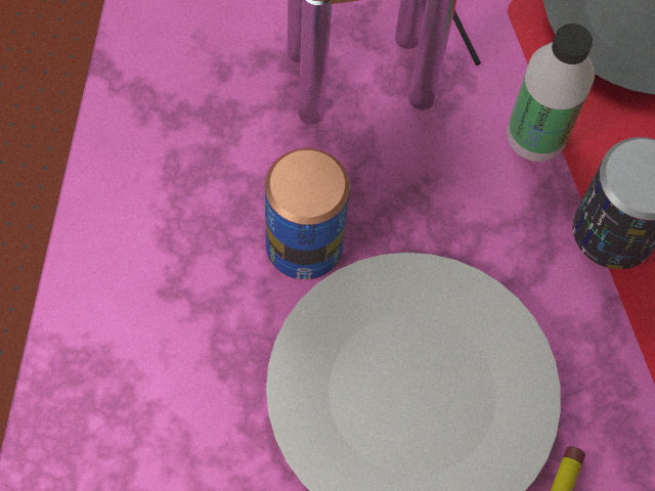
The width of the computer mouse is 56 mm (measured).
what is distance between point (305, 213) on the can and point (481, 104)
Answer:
264 mm
